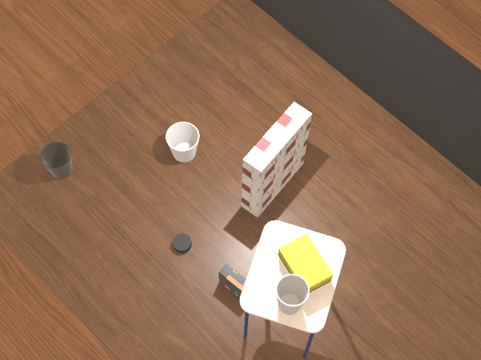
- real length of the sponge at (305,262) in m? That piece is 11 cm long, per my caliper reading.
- 0.11 m
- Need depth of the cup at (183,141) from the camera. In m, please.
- ~2.11 m
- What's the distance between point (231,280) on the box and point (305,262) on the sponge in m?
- ~0.29 m
